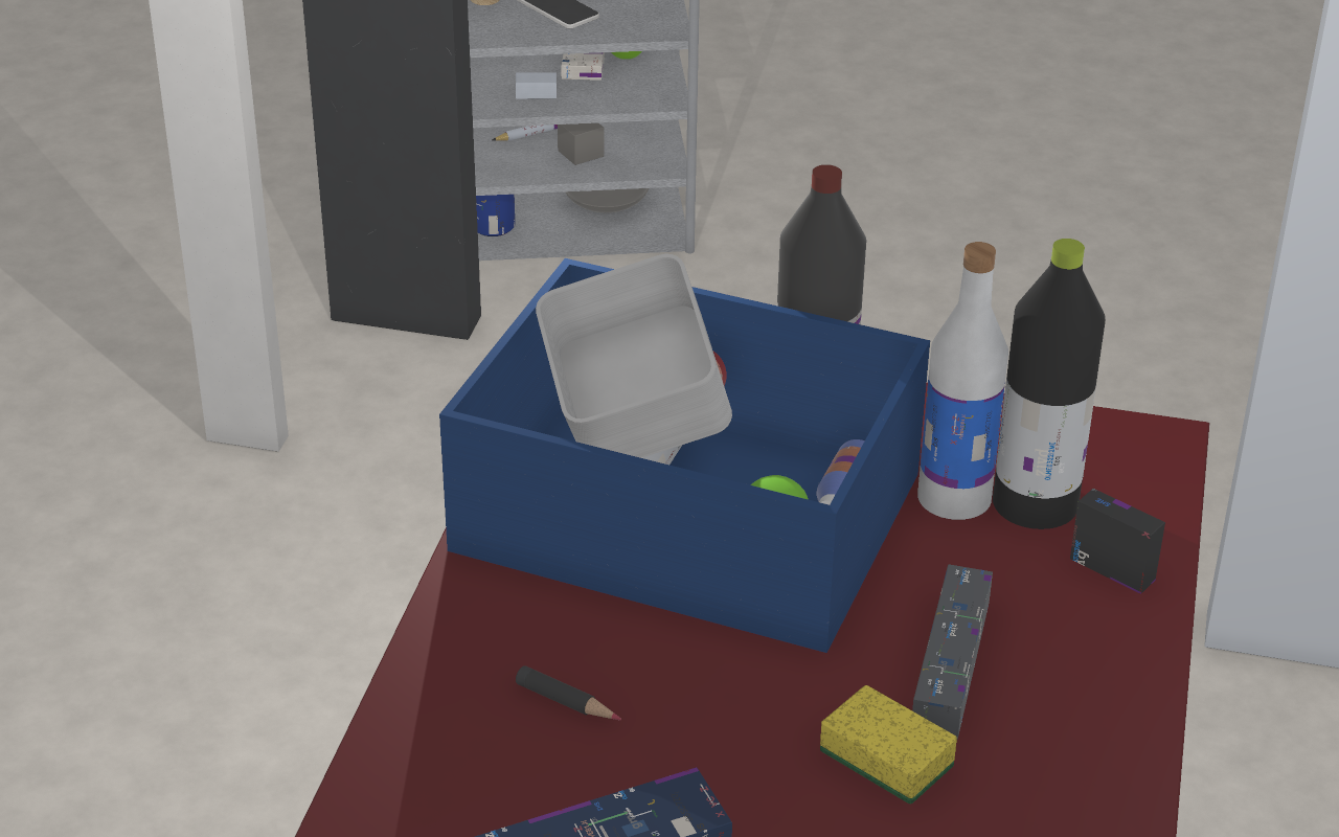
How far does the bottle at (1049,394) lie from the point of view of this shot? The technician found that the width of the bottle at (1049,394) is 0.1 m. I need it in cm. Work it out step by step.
Actual size ≈ 10.0 cm (from the question)
Edge pixels: (1007, 377), (1095, 389)
Apparent size = √((1095 - 1007)² + (389 - 377)²) = 89 px
Focal length ≈ 2370 px
Distance from the camera = focal length × actual size / apparent size = 2370 × 10.0 / 89 = 266.3 cm
